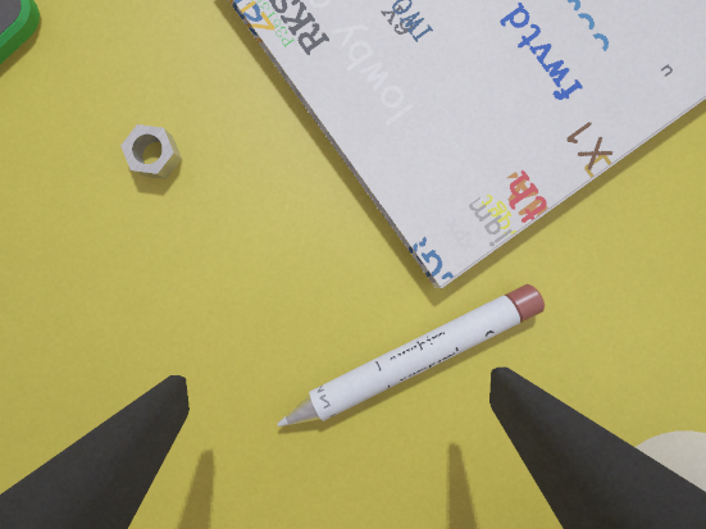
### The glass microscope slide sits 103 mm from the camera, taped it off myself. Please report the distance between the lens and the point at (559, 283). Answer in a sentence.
Seen from the camera, the point at (559, 283) lies at a depth of 165 mm.

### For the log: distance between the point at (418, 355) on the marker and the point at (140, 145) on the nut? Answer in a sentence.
Going straight from the point at (418, 355) on the marker to the point at (140, 145) on the nut covers 122 mm.

